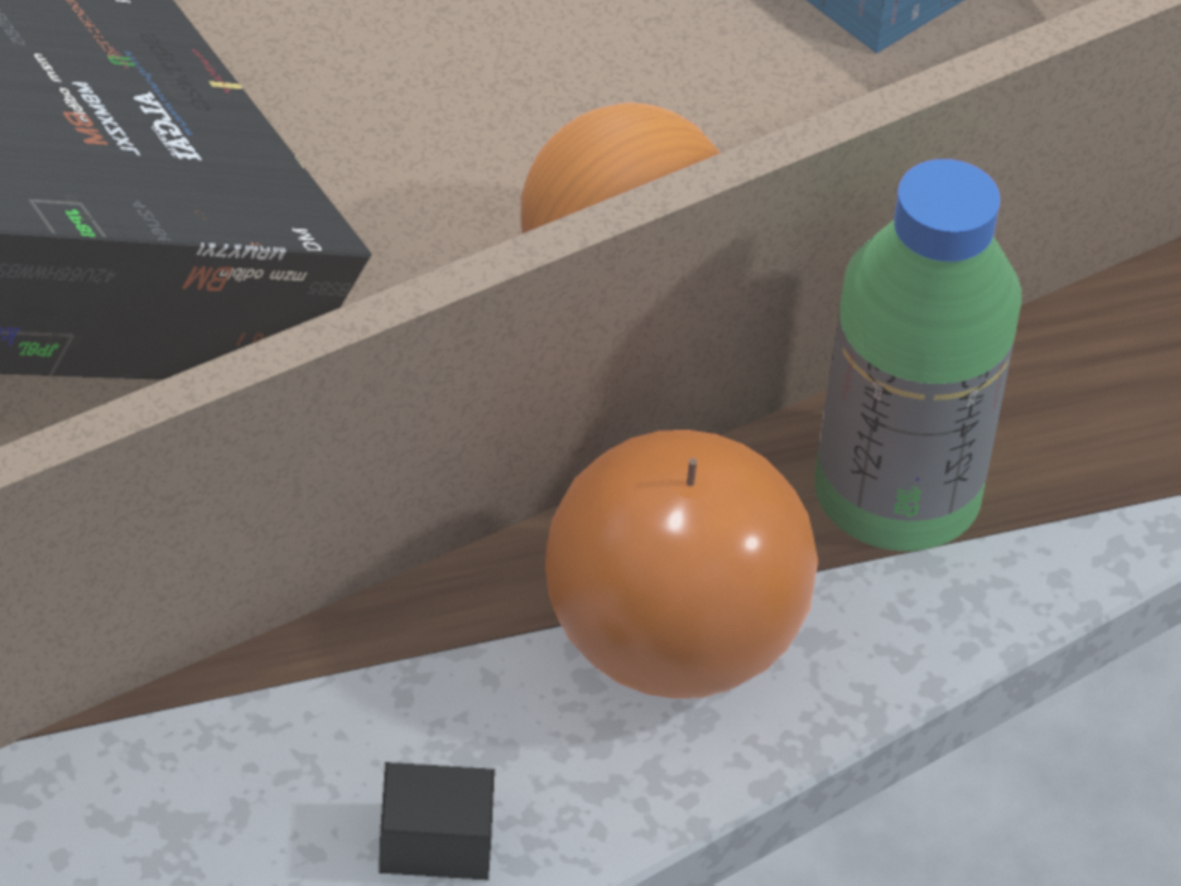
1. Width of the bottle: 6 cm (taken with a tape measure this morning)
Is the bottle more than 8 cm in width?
no
